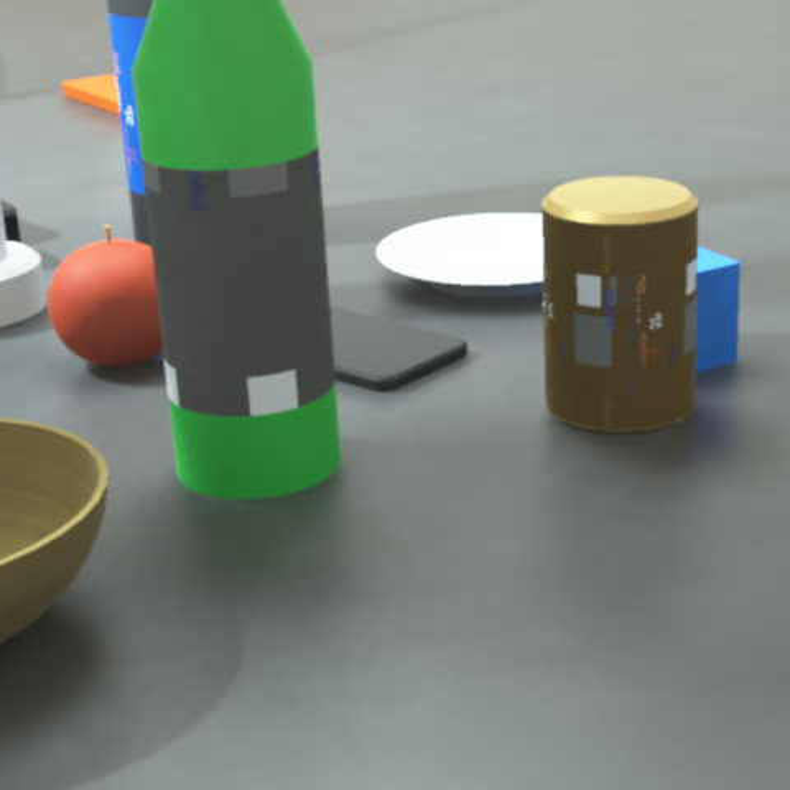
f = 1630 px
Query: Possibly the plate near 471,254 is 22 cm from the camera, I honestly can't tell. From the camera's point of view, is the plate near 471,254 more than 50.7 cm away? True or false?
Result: True.
